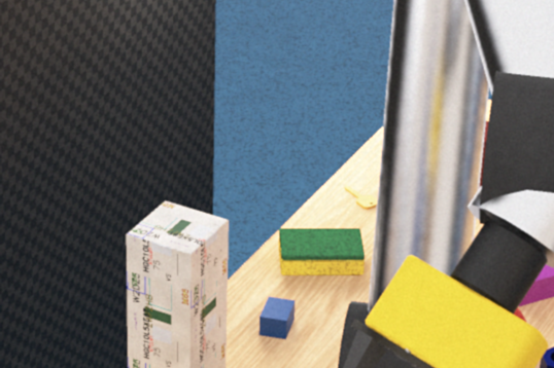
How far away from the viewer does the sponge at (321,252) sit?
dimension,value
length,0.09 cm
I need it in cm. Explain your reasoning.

0.09 cm can't be right, so I'll go by the picture.
Actual size: about 9.0 cm
Edges: (279, 251), (364, 251)
Size in pixels = 364 - 279 = 85 px
Focal length: about 2040 px
Depth = focal length * actual size / size in pixels = 2040 * 9.0 / 85 = 216.0 cm
